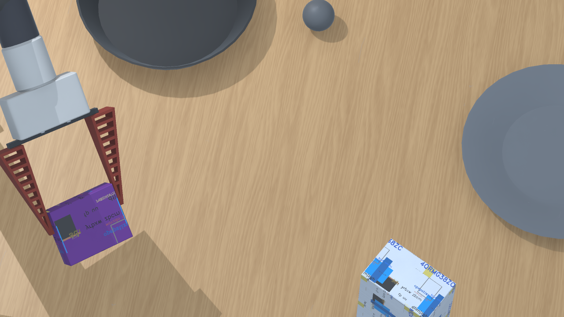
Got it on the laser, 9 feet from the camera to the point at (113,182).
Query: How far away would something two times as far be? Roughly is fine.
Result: 18 feet.
